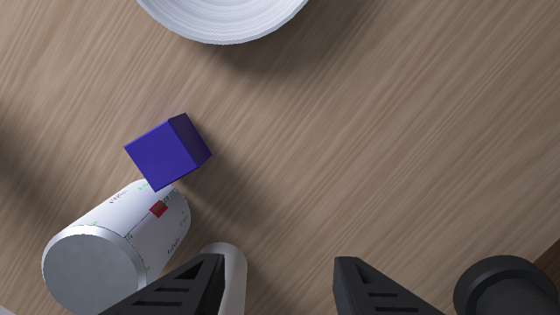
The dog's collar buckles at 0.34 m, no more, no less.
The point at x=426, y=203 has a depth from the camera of 0.324 m.
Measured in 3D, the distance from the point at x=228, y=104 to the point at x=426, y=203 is 0.206 m.
